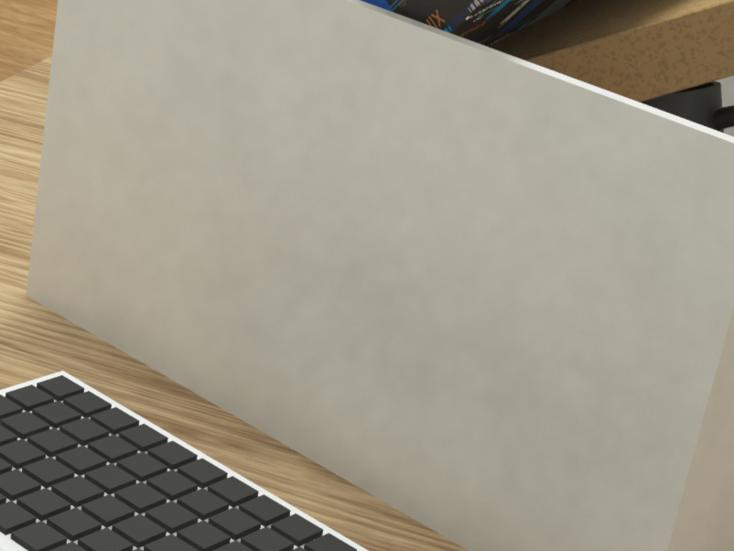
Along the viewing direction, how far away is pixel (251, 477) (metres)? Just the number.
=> 0.813
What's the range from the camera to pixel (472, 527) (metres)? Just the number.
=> 0.782
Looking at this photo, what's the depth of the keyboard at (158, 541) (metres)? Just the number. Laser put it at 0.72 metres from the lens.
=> 0.72
